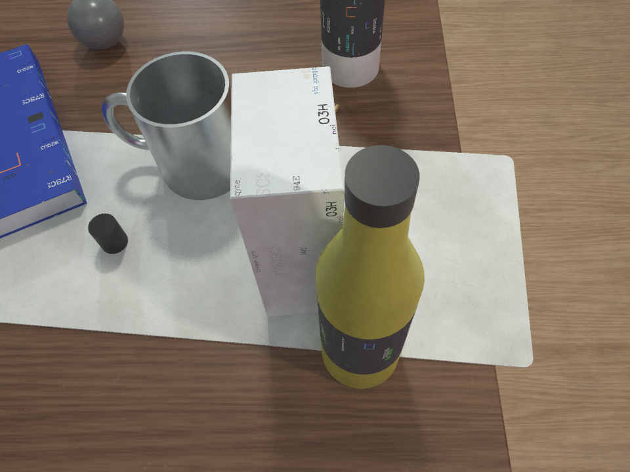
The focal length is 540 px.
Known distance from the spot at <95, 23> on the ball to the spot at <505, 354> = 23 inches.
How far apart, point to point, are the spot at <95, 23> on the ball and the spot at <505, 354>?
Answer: It comes to 23 inches.
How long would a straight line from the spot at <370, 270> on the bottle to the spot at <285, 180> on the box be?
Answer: I get 3.1 inches.
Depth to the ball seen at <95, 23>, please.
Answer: The depth is 25.2 inches.
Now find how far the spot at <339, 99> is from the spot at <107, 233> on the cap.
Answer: It comes to 11.9 inches.
